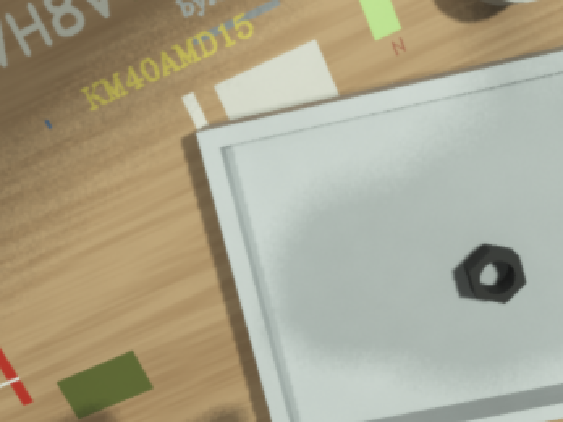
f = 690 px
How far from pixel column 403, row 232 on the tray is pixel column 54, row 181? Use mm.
In the real scene, pixel column 403, row 232 on the tray and pixel column 54, row 181 are separated by 111 mm, point to point.
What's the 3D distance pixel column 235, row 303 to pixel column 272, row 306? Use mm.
Straight-line distance, pixel column 235, row 303 to pixel column 272, row 306: 13 mm.
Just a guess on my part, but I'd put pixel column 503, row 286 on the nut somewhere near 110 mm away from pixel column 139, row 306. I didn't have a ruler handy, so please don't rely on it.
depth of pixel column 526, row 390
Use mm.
Pixel column 526, row 390 is at a depth of 232 mm.
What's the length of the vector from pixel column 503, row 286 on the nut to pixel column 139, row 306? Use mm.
Measured point to point, pixel column 503, row 286 on the nut and pixel column 139, row 306 are 118 mm apart.
